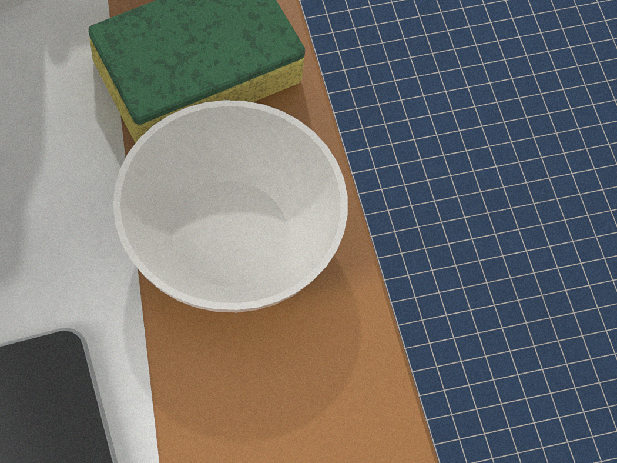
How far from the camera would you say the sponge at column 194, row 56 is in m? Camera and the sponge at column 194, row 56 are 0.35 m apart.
It's 0.35 m away.
